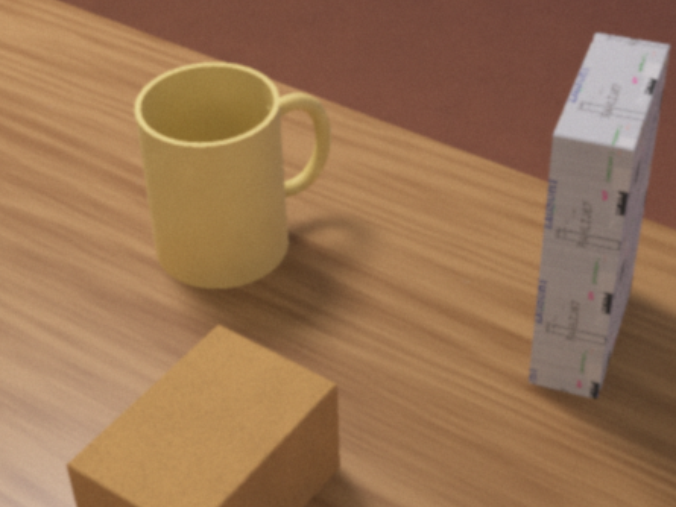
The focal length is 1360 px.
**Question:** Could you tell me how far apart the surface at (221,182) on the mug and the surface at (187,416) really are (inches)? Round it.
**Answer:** The distance is about 6 inches.

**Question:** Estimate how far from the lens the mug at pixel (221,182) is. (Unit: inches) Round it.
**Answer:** It's about 30 inches away.

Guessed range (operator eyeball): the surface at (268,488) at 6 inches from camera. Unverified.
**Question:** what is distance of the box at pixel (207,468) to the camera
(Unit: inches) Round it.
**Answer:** I'd estimate 25 inches.

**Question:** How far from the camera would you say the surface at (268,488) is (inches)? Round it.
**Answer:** 26 inches or so.

